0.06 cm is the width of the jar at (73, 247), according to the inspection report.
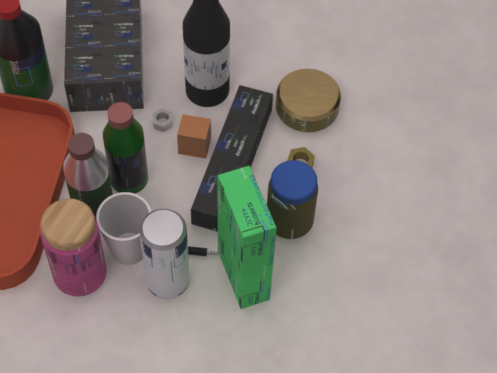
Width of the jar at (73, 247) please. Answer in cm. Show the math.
0.06 cm can't be right, so I'll go by the picture.
Distance ≈ 123.4 cm
Opposite edges: (46, 254), (101, 240)
Apparent size = √((101 - 46)² + (254 - 240)²) = 57 px
Focal length ≈ 1090 px
Real size = distance × apparent size / focal length = 123.4 × 57 / 1090 = 6.5 cm
